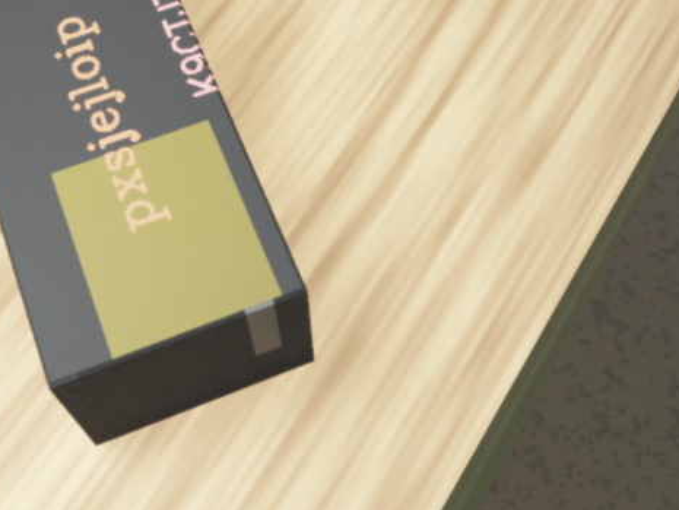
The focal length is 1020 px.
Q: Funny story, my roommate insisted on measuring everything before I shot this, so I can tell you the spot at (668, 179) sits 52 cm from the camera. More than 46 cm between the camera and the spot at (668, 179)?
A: yes
